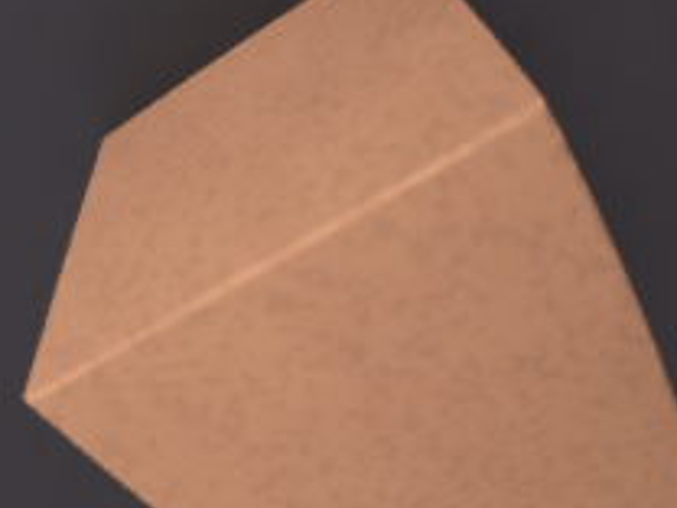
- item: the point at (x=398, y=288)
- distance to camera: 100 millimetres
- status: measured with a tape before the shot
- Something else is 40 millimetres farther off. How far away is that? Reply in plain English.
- That would be 140 millimetres.
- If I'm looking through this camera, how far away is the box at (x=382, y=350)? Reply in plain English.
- The box at (x=382, y=350) sits 105 millimetres from the camera.
